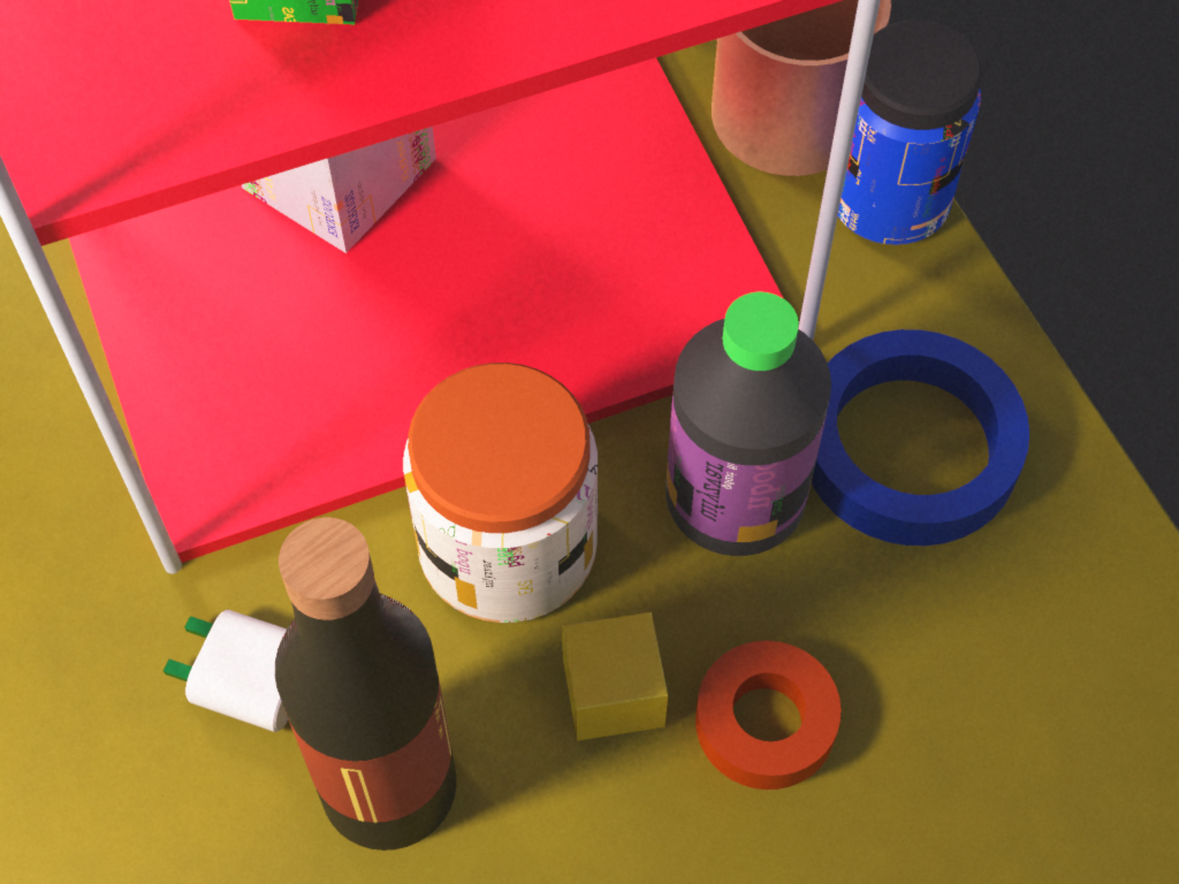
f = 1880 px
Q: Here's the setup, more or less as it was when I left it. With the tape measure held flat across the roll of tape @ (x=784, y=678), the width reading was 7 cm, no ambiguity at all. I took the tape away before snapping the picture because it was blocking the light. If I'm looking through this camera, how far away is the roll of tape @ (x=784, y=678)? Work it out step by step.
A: Actual size ≈ 7.0 cm (from the question)
Opposite edges: (696, 715), (839, 715)
Size in the image = 839 - 696 = 143 px
Depth = focal length · actual size / size in the image = 1880 · 7.0 / 143 = 92.0 cm
